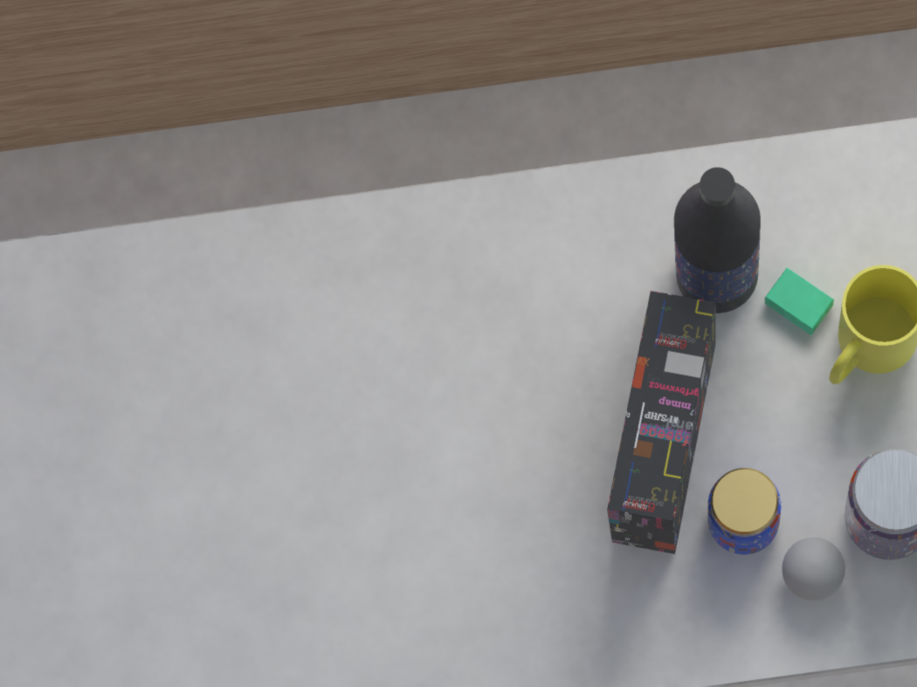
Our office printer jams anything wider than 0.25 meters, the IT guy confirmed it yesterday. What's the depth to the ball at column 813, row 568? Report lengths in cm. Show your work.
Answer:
True size ≈ 5.6 cm
Edges: (782, 568), (844, 568)
Size in pixels = 844 - 782 = 62 px
Focal length ≈ 3710 px
Depth = focal length * true size / size in pixels = 3710 * 5.6 / 62 = 335.1 cm
